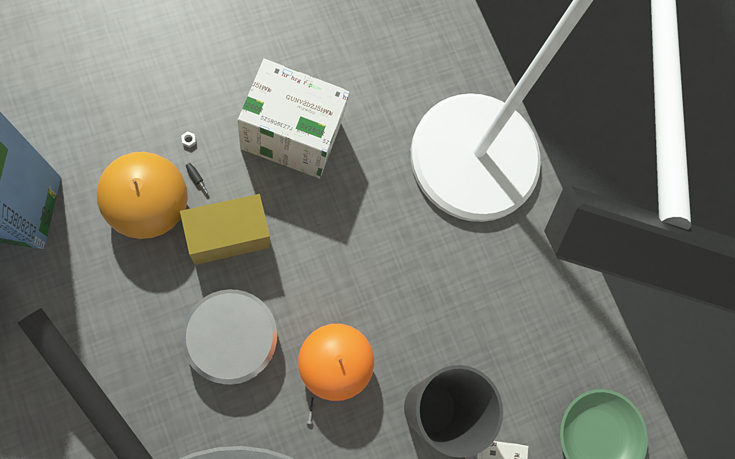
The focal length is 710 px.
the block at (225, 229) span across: 7.2 cm
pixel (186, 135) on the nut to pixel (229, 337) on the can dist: 20.9 cm
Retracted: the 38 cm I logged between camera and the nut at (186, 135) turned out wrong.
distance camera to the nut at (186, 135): 70.4 cm
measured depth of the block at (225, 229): 63.9 cm
